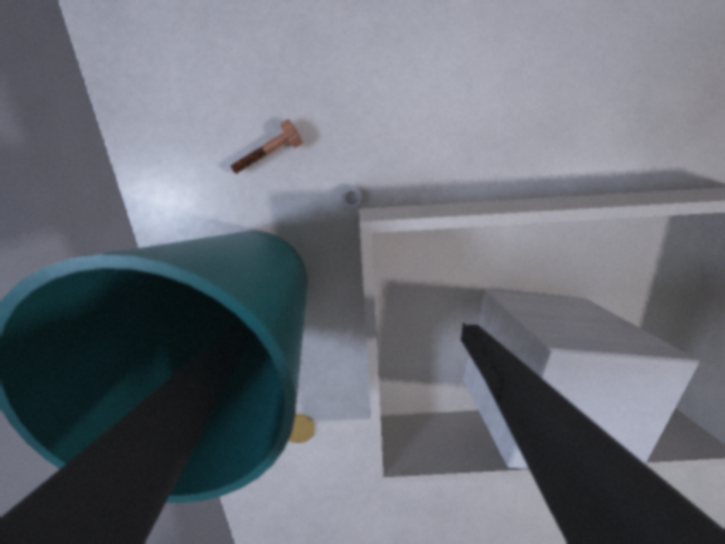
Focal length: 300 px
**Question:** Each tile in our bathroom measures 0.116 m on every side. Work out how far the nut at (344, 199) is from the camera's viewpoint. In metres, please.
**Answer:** It's 0.147 m away.

